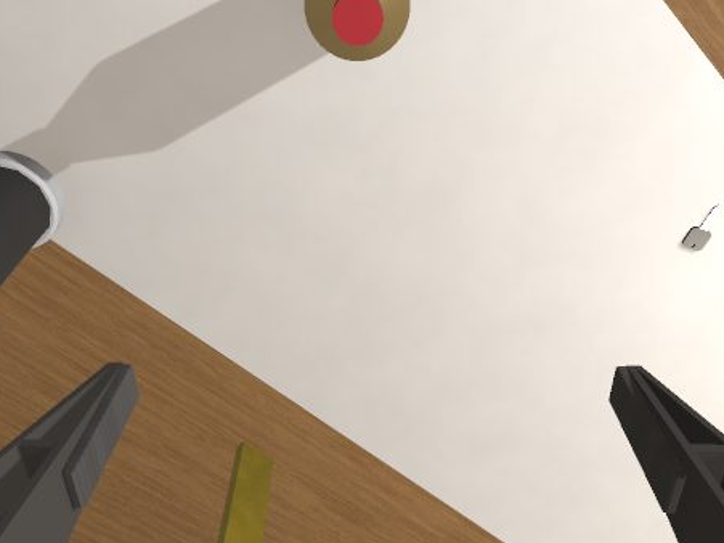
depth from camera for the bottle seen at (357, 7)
Roughly 37.3 cm.
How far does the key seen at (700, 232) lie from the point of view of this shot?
Looks like 61.7 cm.
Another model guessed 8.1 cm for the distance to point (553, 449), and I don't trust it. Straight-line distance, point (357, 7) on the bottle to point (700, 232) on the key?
Straight line: 42.2 cm.
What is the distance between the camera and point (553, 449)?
76.5 cm from the camera.
